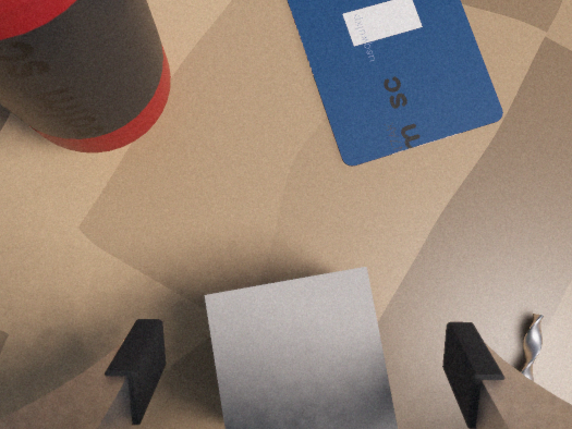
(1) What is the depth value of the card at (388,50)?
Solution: About 17.7 cm
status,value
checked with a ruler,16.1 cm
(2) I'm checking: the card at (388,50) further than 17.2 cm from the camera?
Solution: Nope
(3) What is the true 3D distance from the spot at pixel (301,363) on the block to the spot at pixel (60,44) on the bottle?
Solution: About 7.4 cm
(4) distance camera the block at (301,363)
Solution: About 11.4 cm
